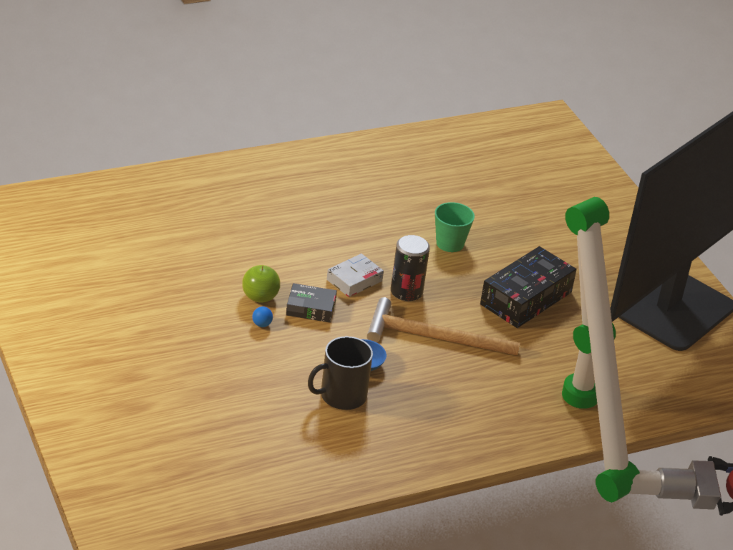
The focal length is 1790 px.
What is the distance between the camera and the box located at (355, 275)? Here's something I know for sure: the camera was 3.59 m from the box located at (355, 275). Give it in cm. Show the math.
Depth = 359.0 cm (from the question)
Answer: 359.0 cm
